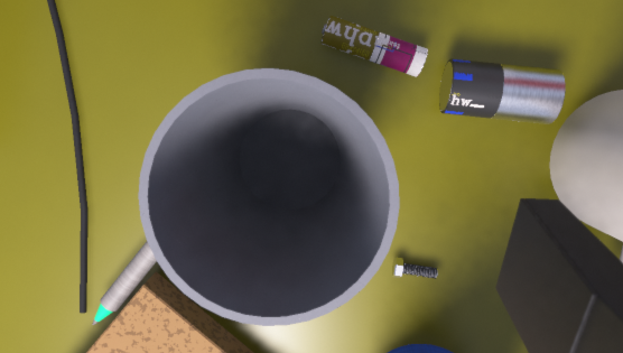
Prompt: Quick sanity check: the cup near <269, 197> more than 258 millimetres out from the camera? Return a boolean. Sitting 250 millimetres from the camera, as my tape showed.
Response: false

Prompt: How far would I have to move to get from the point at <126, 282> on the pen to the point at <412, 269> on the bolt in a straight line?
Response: 140 millimetres

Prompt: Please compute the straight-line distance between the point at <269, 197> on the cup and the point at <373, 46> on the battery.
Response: 86 millimetres

